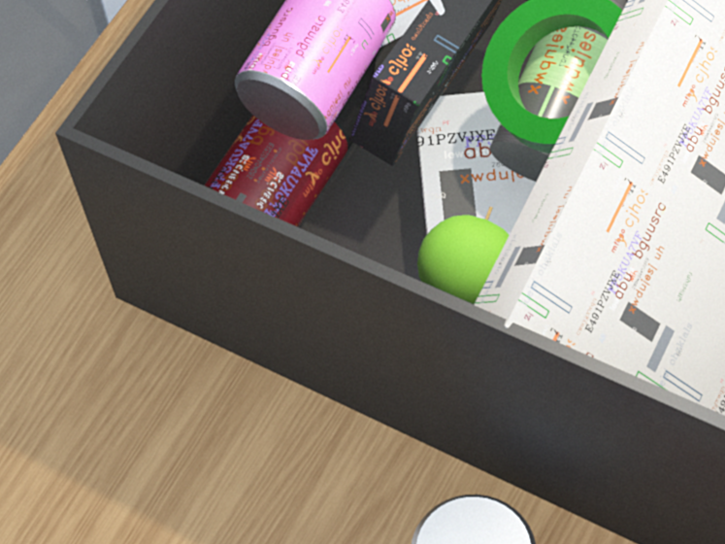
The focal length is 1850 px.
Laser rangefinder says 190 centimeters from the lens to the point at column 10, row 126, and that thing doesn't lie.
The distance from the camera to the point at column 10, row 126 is 190 centimeters.
